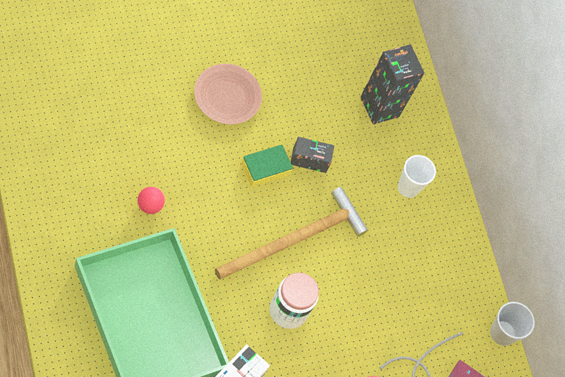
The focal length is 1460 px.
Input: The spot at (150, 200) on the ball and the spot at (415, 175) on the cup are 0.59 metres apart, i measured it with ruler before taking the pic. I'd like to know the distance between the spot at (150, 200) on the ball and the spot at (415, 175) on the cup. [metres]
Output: 0.59
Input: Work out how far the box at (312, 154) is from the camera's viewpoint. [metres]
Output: 3.11
